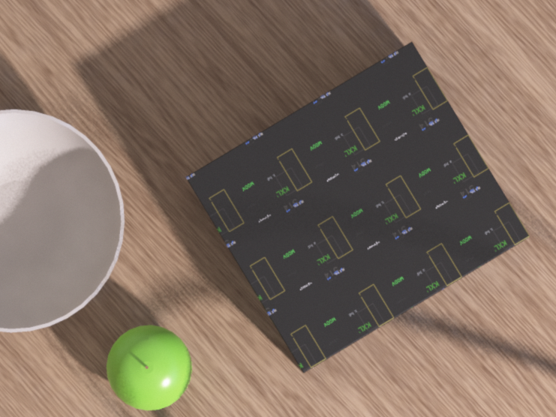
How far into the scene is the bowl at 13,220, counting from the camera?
281 centimeters

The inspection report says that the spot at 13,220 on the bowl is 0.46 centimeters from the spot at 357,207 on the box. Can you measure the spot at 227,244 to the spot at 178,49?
21 centimeters

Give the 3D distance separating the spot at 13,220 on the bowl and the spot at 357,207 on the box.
Roughly 32 centimeters. The 0.46 centimeters figure must have the wrong number or unit.

